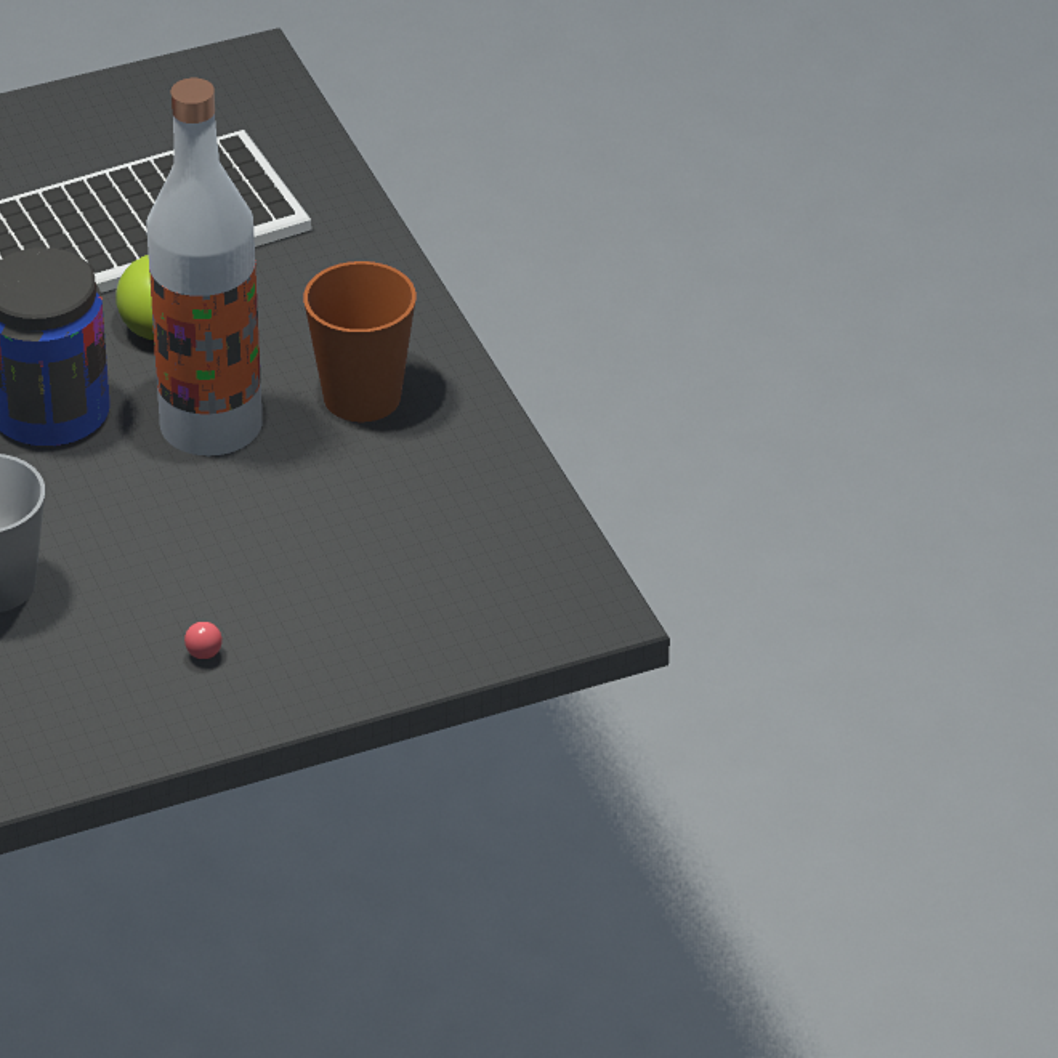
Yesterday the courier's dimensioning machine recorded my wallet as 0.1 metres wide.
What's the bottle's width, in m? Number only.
0.07

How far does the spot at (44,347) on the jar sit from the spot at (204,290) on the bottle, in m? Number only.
0.13

